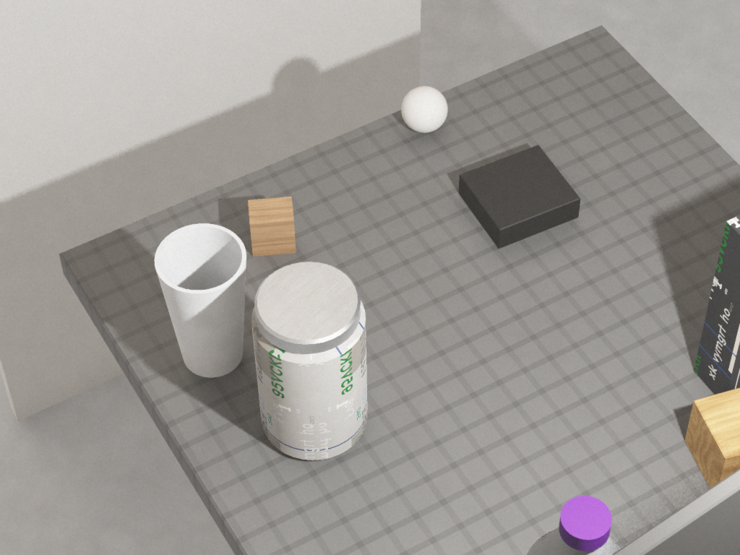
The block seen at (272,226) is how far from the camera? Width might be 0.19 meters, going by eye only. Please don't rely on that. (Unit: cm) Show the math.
True size ≈ 3.5 cm
Edge pixels: (250, 228), (294, 224)
Apparent size = √((294 - 250)² + (228 - 224)²) = 44 px
Focal length ≈ 1760 px
Depth = focal length × true size / apparent size = 1760 × 3.5 / 44 = 140.0 cm
